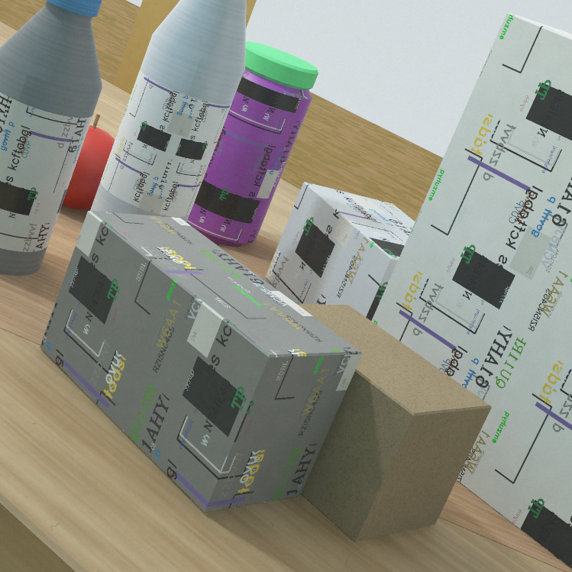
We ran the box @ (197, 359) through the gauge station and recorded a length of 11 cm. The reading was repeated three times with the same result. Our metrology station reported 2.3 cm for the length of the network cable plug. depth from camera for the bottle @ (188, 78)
around 50.9 cm
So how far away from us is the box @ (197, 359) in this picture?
around 36.6 cm
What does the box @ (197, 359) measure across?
around 7.1 cm
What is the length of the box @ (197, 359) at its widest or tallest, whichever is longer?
11 cm
